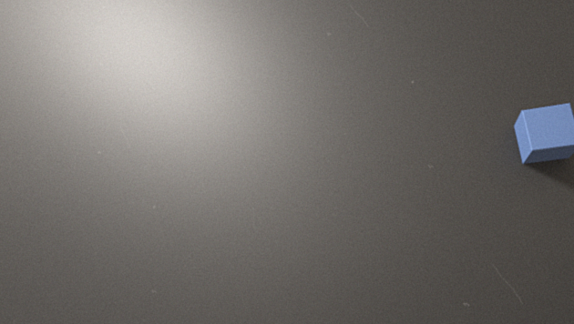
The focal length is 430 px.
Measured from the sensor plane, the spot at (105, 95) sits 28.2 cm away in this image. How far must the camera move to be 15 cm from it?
13.2 cm

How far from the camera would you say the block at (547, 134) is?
17.7 cm

